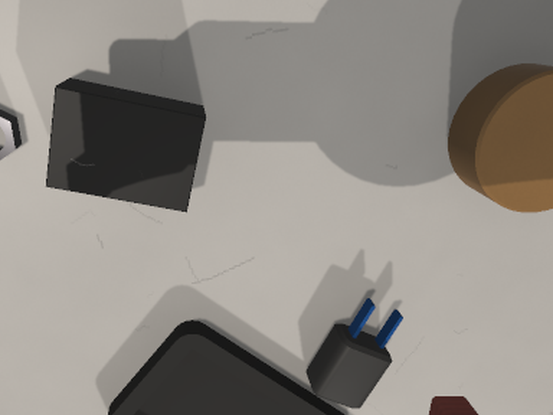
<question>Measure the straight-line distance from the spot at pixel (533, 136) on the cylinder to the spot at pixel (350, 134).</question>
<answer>5.7 cm</answer>
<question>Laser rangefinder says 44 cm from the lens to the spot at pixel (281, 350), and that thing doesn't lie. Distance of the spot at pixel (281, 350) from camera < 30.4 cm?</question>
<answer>No</answer>
